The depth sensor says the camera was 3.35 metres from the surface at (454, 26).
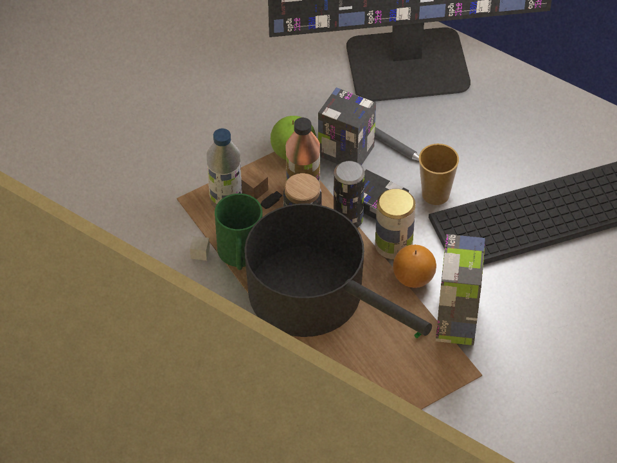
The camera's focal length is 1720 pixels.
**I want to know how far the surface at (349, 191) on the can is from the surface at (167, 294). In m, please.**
about 0.51 metres

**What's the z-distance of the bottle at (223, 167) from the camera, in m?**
about 2.23 metres

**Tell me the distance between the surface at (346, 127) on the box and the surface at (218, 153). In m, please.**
about 0.18 metres

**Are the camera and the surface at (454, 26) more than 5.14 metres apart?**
no

